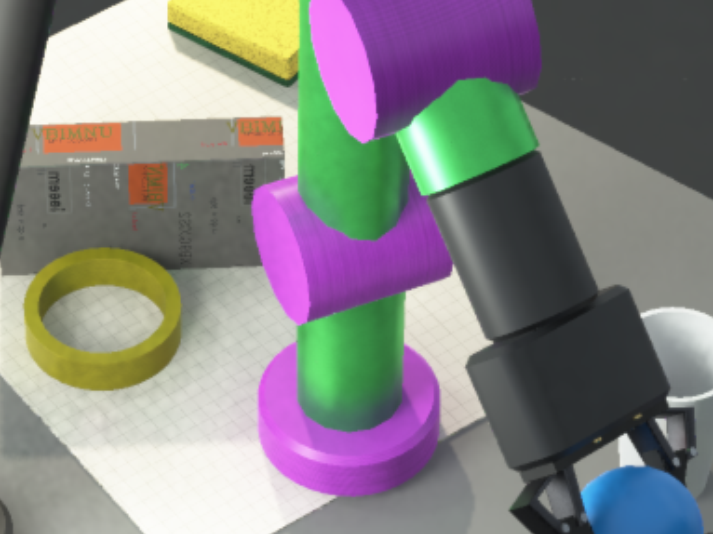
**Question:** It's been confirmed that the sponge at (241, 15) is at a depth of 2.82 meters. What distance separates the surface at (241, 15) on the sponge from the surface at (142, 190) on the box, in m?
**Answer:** 0.21 meters

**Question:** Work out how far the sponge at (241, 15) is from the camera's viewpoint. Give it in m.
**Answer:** 2.82 meters

